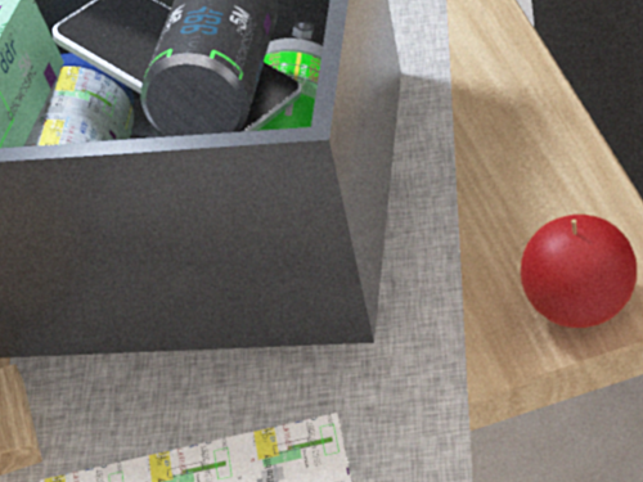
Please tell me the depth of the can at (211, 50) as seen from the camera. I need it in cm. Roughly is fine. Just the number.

107

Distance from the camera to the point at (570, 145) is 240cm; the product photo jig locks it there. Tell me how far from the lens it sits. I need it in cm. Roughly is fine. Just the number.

240

